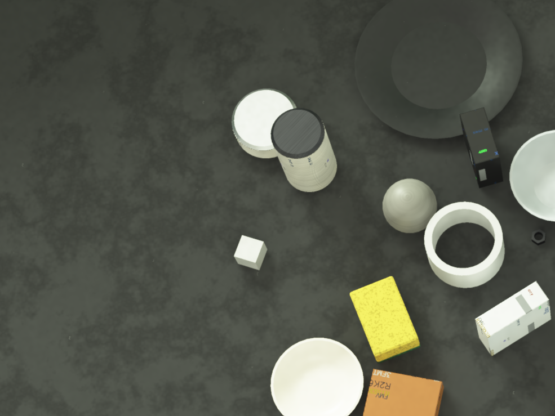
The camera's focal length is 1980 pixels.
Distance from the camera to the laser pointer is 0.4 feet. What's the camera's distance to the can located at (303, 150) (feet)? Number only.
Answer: 7.8
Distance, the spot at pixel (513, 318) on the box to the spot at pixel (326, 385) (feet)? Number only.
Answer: 0.8
